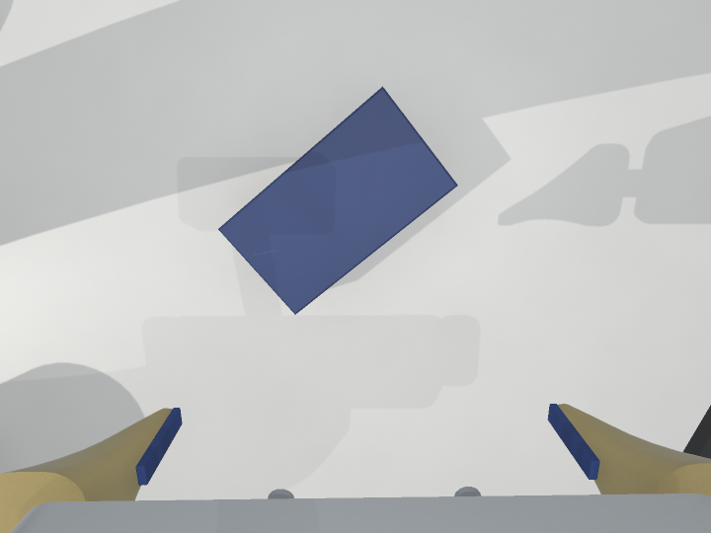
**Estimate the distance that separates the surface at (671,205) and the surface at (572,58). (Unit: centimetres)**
8.8

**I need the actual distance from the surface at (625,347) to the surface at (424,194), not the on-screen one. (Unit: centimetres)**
14.3

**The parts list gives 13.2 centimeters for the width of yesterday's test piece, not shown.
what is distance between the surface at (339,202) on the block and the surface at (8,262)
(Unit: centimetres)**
17.7

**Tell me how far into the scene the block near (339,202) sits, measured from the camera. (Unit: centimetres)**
20.1

